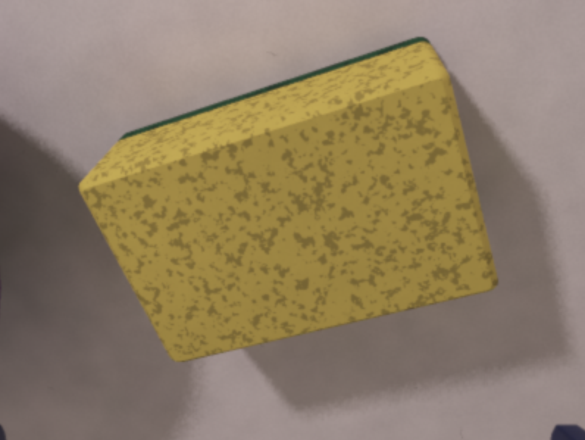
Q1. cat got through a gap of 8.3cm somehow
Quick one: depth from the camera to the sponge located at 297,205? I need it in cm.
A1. About 16 centimetres.

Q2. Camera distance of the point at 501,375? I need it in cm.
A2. About 23 centimetres.

